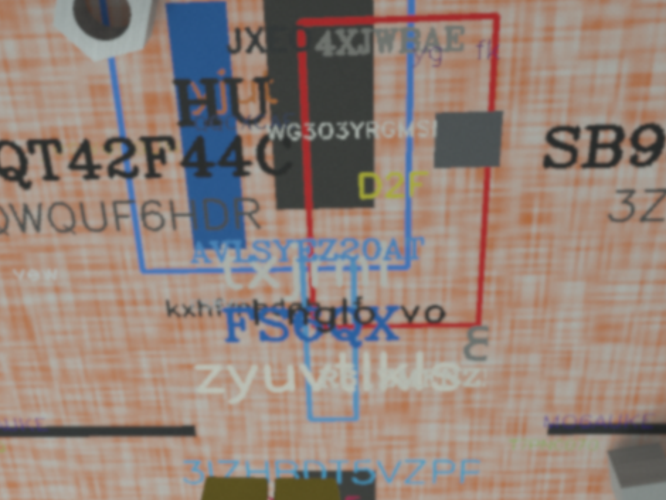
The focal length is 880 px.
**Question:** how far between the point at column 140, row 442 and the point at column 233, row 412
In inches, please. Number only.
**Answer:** 1.9

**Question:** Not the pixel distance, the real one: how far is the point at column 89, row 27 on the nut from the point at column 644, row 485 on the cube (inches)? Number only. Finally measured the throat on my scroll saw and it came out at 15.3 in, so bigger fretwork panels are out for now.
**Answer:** 11.9

